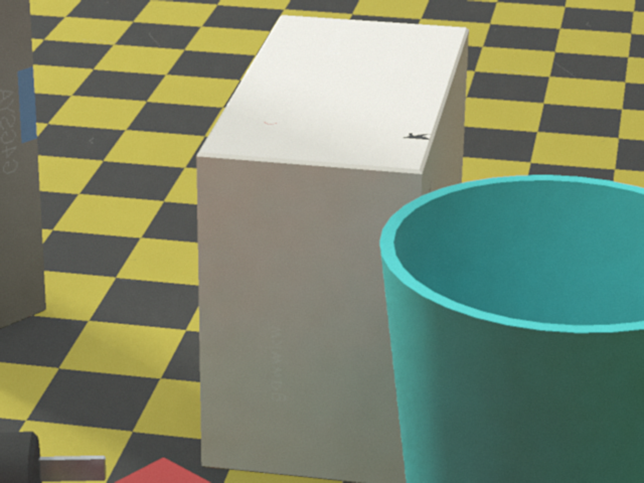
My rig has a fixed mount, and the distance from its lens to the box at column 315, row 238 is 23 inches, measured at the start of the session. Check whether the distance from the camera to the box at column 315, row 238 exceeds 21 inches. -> Yes.
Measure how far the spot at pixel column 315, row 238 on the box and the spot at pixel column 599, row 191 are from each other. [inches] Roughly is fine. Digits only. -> 3
